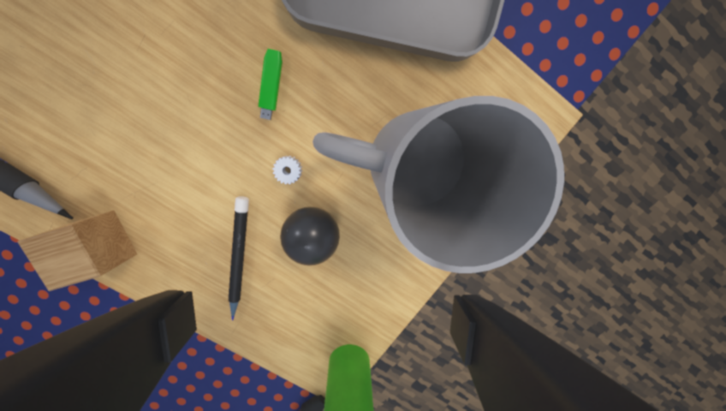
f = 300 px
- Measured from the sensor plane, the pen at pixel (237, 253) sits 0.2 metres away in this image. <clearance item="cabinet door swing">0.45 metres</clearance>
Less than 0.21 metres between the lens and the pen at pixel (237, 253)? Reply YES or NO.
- YES
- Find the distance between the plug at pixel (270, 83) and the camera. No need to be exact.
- The depth is 0.18 metres.
